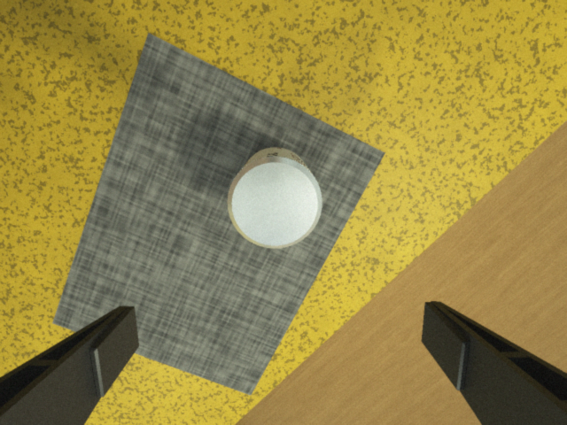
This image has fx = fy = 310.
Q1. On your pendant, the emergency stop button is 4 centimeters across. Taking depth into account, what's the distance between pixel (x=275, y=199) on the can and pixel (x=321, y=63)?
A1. Close to 17 centimeters.

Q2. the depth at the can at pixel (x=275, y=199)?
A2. About 24 centimeters from the camera.

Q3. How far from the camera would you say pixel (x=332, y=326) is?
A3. Around 40 centimeters.

